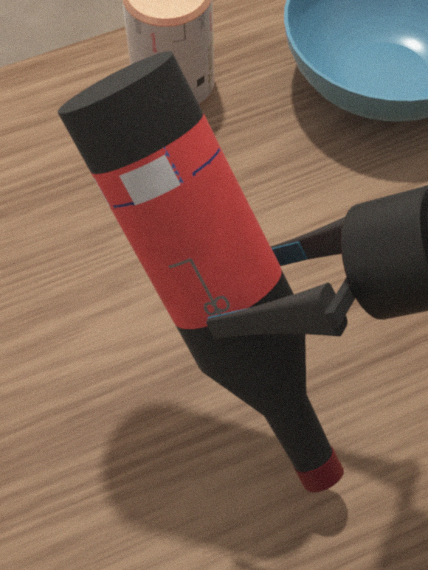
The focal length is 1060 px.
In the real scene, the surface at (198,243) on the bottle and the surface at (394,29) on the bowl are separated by 45 centimetres, point to point.
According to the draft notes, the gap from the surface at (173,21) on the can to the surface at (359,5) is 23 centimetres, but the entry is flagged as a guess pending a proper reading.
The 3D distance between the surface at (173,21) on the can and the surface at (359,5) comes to 22 centimetres.
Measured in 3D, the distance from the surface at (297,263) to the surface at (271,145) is 12 centimetres.
